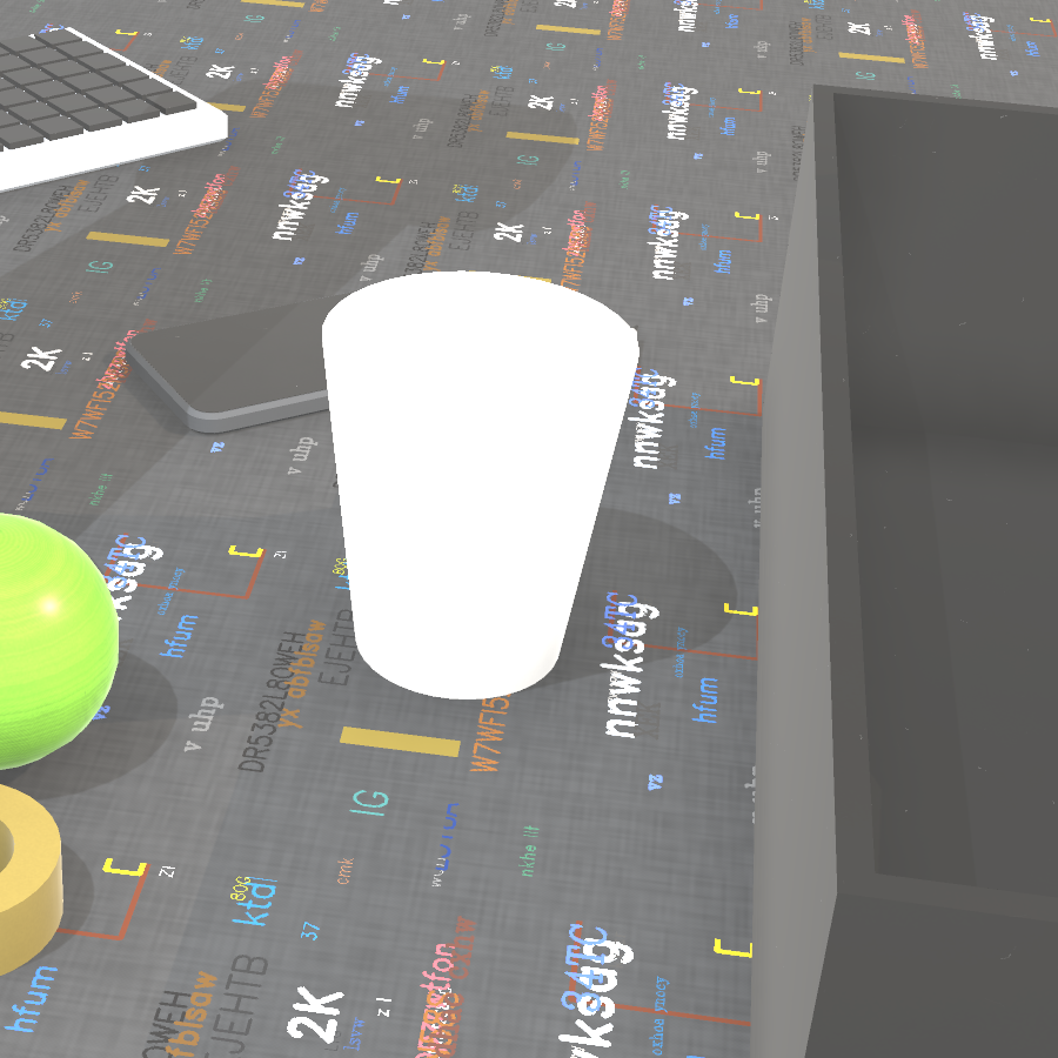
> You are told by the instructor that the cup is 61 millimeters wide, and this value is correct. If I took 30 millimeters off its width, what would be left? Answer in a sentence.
That would be 31 millimeters.
